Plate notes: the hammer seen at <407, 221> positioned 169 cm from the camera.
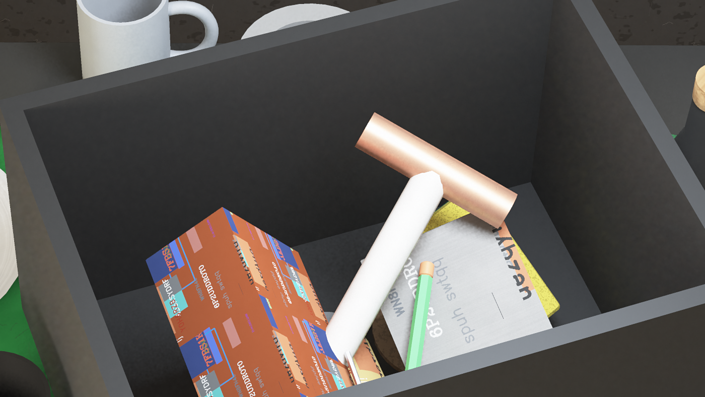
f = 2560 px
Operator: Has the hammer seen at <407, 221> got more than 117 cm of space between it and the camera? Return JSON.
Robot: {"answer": true}
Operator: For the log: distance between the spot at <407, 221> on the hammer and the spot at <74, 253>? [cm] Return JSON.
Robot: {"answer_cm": 24}
